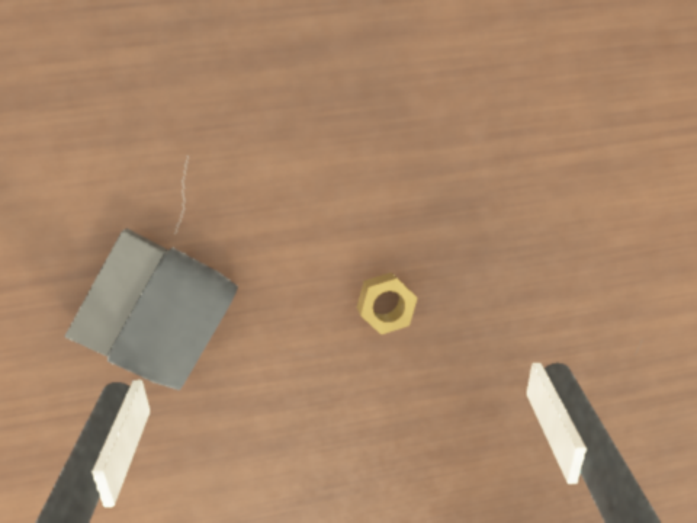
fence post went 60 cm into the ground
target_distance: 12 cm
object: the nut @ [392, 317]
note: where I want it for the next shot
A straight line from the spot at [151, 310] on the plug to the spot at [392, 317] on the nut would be 5.8 cm long.
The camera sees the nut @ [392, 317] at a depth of 14.1 cm.
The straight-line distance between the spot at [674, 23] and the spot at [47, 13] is 14.8 cm.
